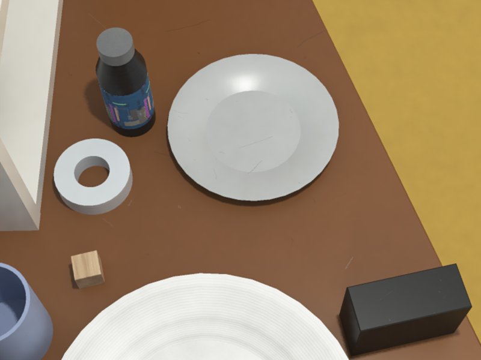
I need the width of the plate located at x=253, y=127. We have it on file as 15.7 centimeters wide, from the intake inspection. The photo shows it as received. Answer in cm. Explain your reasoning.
True span ≈ 15.7 cm (from the question)
So the width is 15.7 cm.
